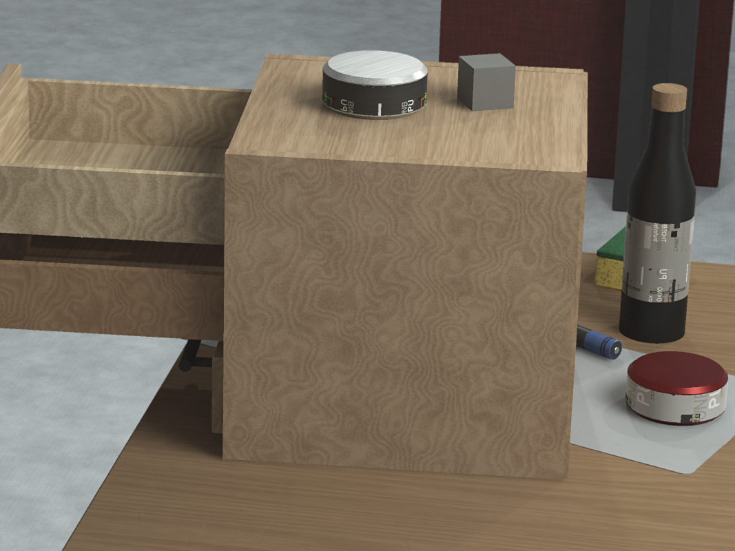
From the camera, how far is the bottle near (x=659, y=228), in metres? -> 2.26 m.
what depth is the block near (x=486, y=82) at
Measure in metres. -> 2.07 m.
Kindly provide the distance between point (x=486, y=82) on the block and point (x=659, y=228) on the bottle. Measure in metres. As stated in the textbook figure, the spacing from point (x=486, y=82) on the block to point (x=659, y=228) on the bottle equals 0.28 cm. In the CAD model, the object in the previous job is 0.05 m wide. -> Roughly 0.28 m. The 0.28 cm figure must have the wrong number or unit.
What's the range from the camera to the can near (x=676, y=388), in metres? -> 2.12 m.
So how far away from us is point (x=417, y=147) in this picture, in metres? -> 1.98 m.
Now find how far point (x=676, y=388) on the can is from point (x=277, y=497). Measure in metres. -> 0.36 m.
